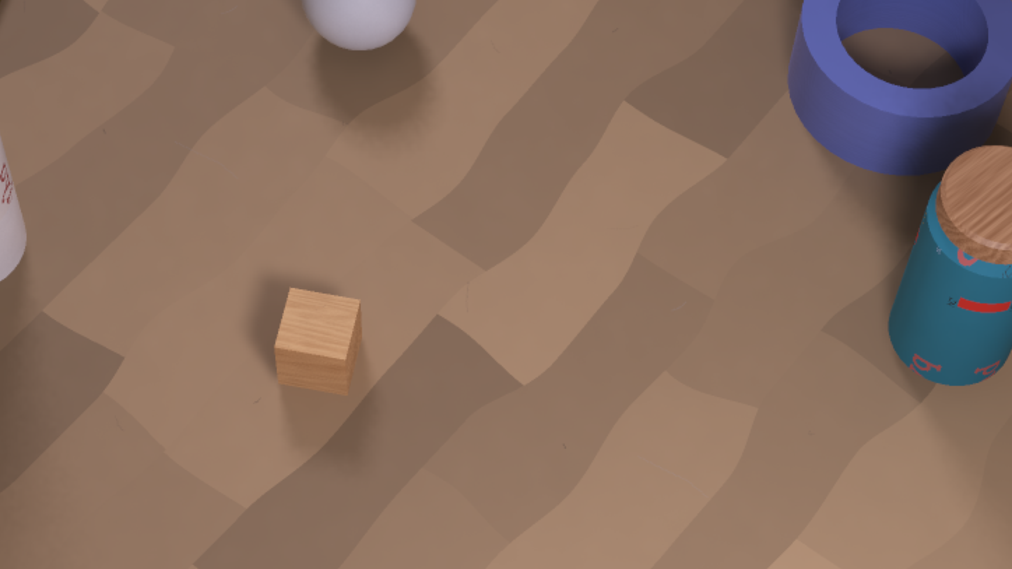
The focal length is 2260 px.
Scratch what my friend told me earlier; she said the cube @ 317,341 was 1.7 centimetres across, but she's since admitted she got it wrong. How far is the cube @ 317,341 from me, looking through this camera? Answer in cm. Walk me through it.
True span ≈ 3.6 cm
Endpoints: (279, 334), (357, 348)
Span in the image = √((357 − 279)² + (348 − 334)²) = 79 px
Distance = focal length × true span / span in the image = 2260 × 3.6 / 79 = 103.0 cm
